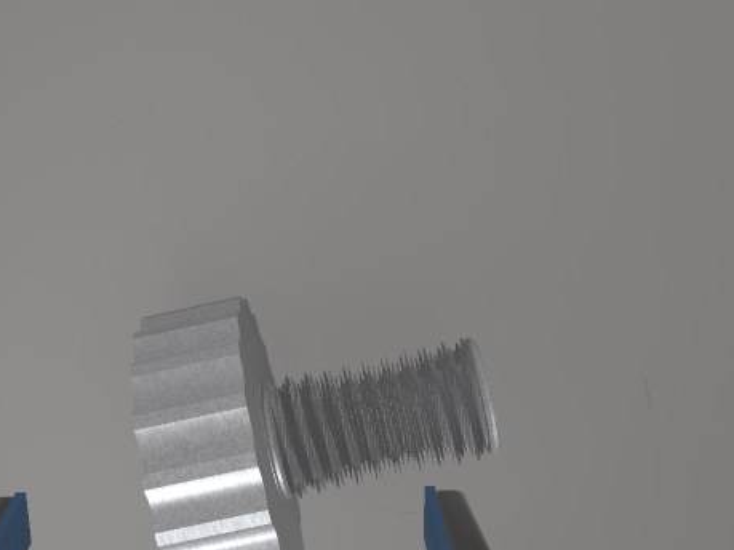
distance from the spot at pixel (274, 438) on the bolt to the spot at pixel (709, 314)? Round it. 9 centimeters
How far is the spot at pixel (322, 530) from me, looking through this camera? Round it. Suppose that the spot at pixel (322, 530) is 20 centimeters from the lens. 20 centimeters
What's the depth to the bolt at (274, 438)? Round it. 15 centimeters
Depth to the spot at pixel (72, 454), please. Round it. 18 centimeters
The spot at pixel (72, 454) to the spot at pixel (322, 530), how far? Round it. 5 centimeters
